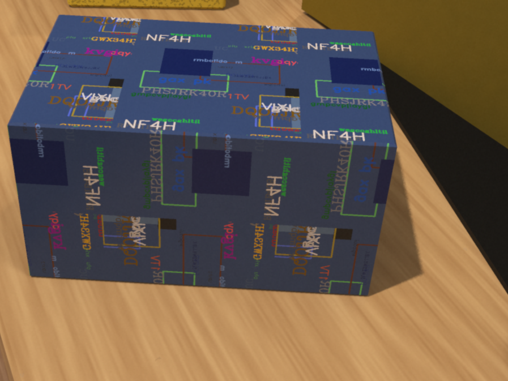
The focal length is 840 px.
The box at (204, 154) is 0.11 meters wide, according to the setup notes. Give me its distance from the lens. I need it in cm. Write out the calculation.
Physical size ≈ 11.0 cm, as given
Edge pixels: (10, 143), (393, 164)
Size in pixels = sqrt((393 - 10)^2 + (164 - 143)^2) = 384 px
Depth = focal length * physical size / size in pixels = 840 * 11.0 / 384 = 24.1 cm
